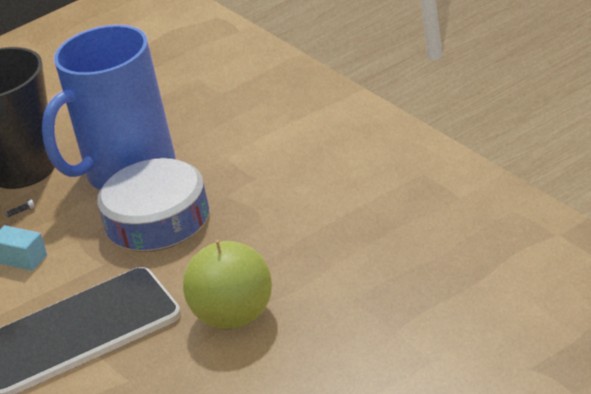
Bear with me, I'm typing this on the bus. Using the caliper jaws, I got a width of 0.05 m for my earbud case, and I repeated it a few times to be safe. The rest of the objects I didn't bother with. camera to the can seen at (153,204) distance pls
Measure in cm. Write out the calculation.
Real span ≈ 8.3 cm
Edges: (102, 218), (205, 192)
Span in the image = √((205 - 102)² + (218 - 192)²) = 106 px
Focal length ≈ 1610 px
Distance from the camera = focal length × real span / span in the image = 1610 × 8.3 / 106 = 126.1 cm
